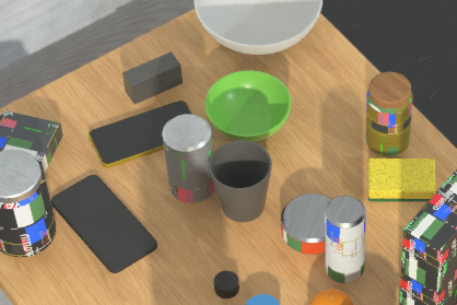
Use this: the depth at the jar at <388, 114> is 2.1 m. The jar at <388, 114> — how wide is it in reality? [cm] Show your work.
Distance = 210.0 cm, as given
Edges: (366, 114), (411, 114)
Size in the image = 411 - 366 = 45 px
Focal length ~ 1670 px
Physical size = distance * size in the image / focal length = 210.0 * 45 / 1670 = 5.7 cm
